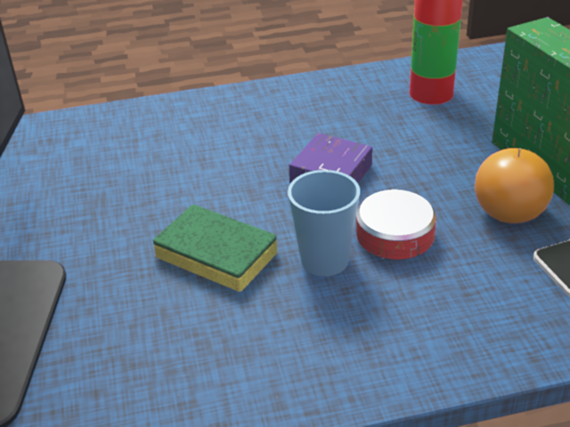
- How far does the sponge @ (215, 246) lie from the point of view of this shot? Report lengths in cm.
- 87.4 cm.
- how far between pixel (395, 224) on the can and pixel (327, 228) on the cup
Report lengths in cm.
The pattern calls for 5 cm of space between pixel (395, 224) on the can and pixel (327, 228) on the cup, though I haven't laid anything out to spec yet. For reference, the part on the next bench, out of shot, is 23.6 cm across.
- 9.4 cm.
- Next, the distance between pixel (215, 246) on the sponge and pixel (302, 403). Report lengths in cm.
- 20.8 cm.
